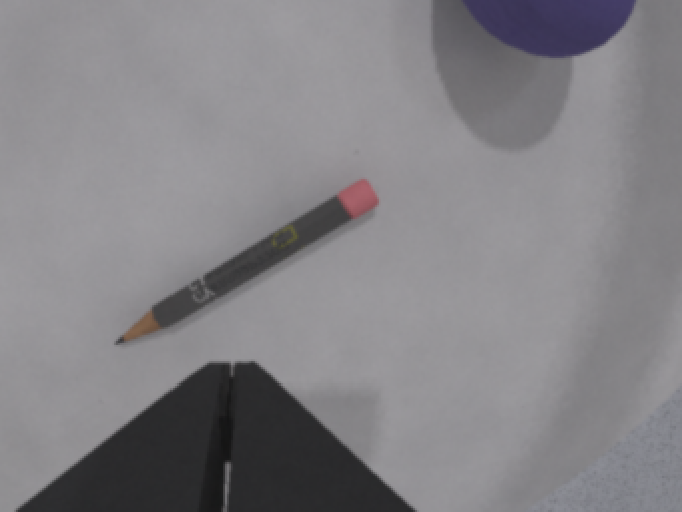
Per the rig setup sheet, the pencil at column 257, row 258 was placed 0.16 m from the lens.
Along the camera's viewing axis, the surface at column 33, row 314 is 0.162 m out.
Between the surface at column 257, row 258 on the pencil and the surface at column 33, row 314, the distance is 0.11 m.
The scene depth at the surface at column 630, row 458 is 1.674 m.
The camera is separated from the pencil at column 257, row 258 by 0.16 m.
